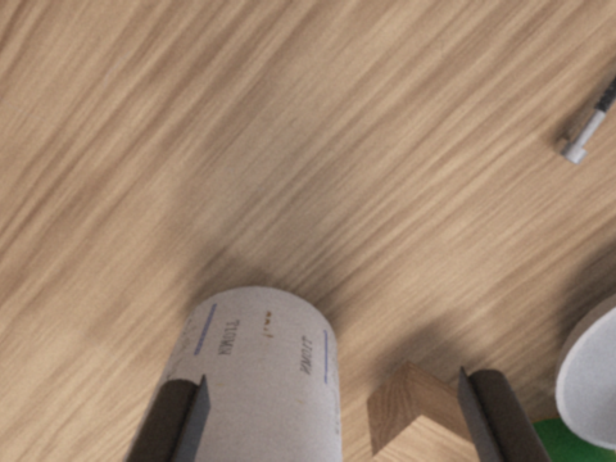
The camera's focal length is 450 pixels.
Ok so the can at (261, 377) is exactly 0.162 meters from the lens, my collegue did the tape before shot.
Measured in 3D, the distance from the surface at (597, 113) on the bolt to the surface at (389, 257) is 0.103 meters.
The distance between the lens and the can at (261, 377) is 0.162 meters.
